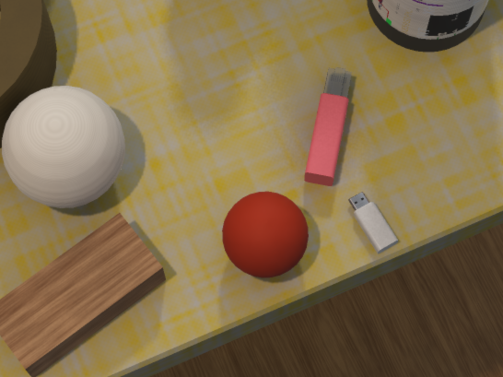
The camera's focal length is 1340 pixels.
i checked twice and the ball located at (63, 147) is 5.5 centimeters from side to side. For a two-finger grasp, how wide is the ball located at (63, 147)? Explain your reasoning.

Actual size = 5.5 cm (from the question)
There's nothing to calculate: the width is 5.5 cm.
